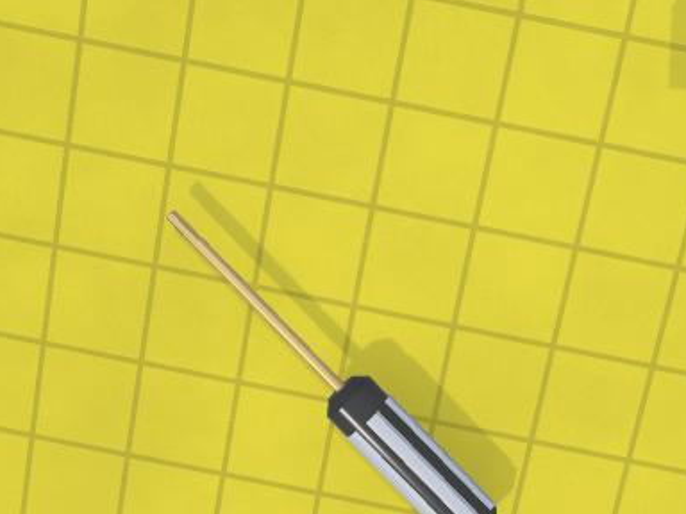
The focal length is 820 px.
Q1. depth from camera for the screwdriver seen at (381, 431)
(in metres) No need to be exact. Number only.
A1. 0.21

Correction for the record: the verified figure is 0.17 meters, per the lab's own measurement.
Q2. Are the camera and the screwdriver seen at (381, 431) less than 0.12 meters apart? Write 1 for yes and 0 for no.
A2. 0

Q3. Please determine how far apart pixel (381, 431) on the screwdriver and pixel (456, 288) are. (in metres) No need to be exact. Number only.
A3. 0.03

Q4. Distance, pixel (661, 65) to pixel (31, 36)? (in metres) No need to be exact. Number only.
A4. 0.13

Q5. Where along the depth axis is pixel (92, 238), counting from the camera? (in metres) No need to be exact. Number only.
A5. 0.19

